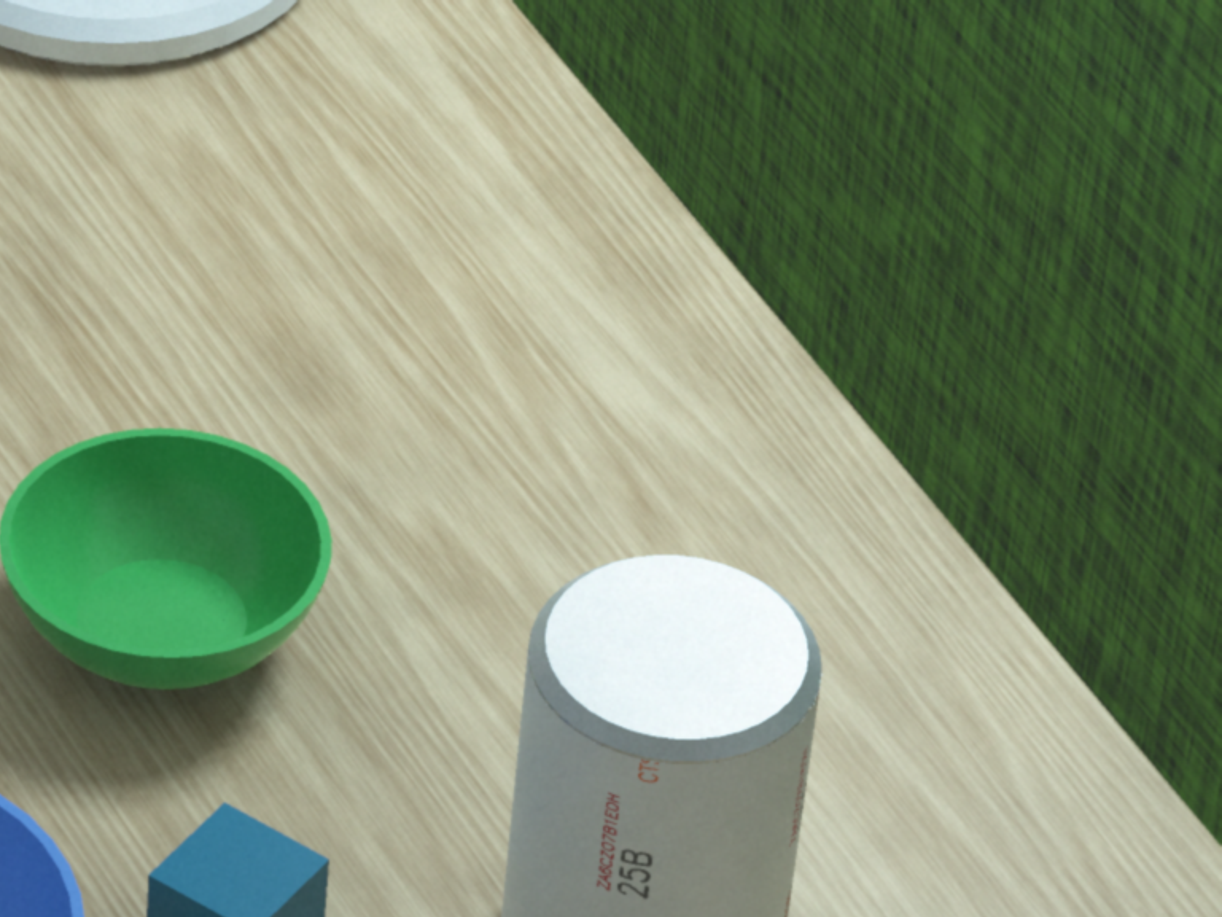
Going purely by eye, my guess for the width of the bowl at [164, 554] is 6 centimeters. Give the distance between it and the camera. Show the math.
Actual size ~ 8.9 cm
Endpoints: (2, 558), (330, 558)
Size in pixels = 330 - 2 = 328 px
Focal length ~ 7050 px
Distance = focal length * actual size / size in pixels = 7050 * 8.9 / 328 = 191.3 cm
